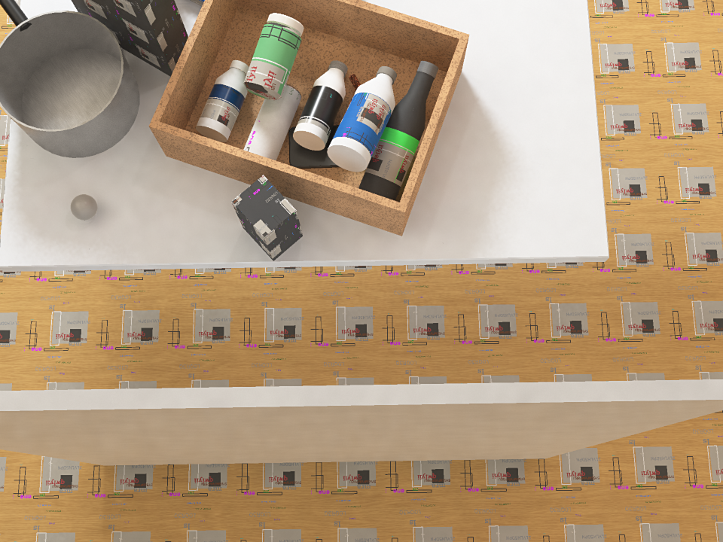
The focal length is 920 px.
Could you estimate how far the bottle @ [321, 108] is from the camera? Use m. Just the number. 1.43
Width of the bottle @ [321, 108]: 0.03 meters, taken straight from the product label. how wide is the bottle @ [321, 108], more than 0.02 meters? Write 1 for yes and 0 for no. 1
